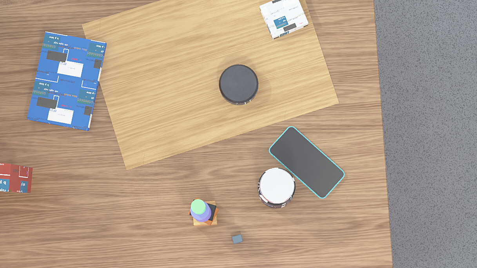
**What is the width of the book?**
Around 0.13 m

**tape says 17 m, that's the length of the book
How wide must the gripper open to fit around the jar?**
Around 0.08 m

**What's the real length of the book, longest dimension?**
About 0.2 m, going by the photo. Is 17 m a typo?

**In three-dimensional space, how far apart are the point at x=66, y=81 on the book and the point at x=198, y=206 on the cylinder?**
Around 0.46 m

